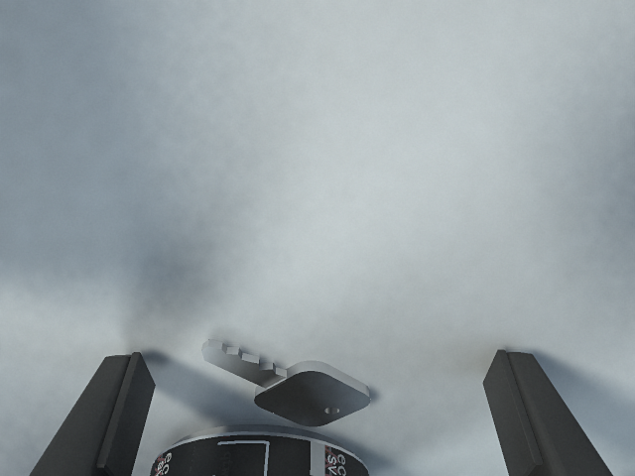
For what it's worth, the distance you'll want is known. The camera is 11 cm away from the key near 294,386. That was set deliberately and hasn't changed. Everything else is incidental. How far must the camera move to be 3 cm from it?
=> 8 cm
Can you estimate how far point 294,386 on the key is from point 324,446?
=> 2.9 cm
